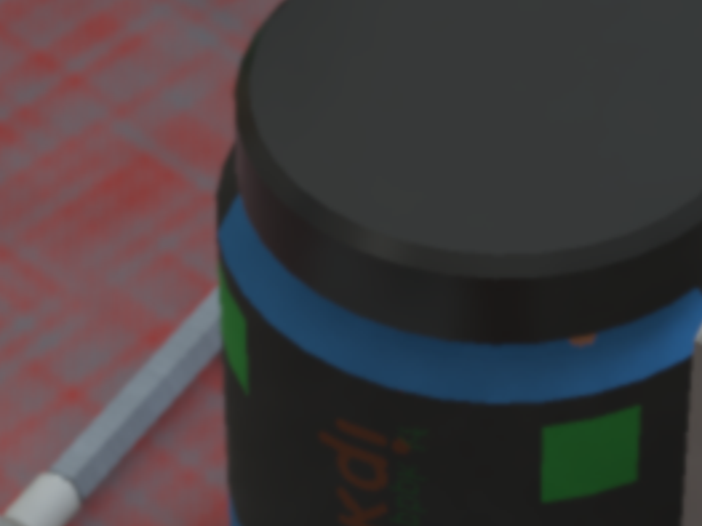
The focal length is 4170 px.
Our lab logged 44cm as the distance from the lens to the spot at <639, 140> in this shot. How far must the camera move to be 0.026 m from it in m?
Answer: 0.414 m.
